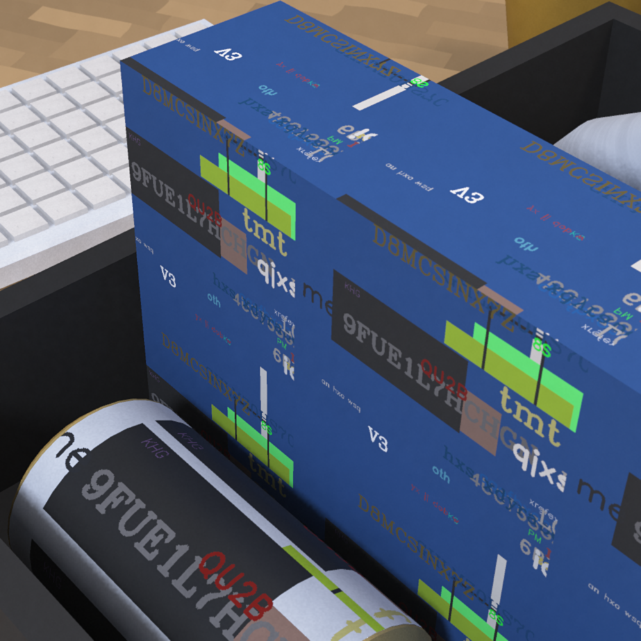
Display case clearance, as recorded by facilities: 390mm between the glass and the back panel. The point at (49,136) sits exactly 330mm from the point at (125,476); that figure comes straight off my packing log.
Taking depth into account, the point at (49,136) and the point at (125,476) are 330mm apart.
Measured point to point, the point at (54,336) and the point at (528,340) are 240mm apart.
